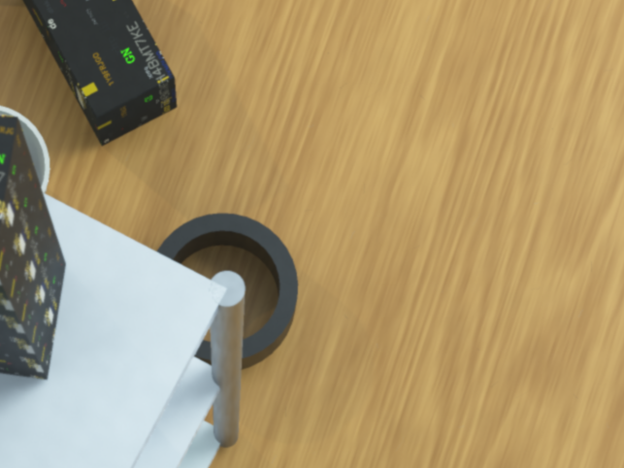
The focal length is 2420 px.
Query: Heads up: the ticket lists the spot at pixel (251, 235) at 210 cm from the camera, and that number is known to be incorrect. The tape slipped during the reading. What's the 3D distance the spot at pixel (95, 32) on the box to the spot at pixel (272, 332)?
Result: 23.2 cm.
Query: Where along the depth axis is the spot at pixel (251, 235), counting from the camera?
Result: 161.1 cm.
